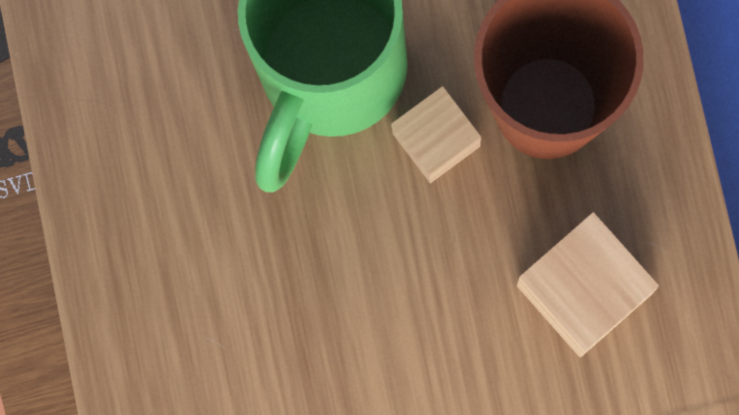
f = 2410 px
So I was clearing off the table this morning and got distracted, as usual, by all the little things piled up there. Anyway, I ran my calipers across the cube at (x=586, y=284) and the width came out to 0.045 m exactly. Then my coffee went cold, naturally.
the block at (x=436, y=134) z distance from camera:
1.029 m.
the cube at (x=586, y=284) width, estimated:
0.045 m.
